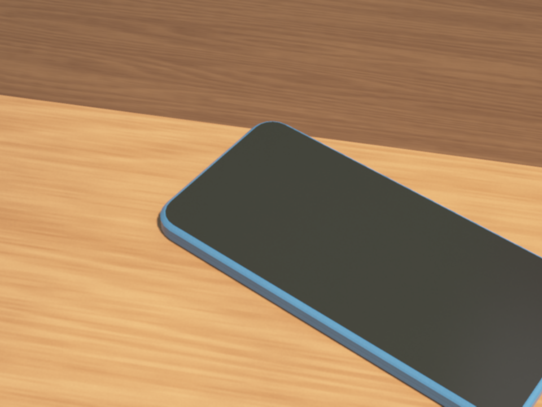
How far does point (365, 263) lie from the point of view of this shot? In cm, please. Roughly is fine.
Around 37 centimetres.

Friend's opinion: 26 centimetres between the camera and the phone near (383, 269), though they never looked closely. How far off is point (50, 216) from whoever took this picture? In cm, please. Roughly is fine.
Depth: 39 centimetres.

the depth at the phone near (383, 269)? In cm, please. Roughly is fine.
The camera is 37 centimetres from the phone near (383, 269).

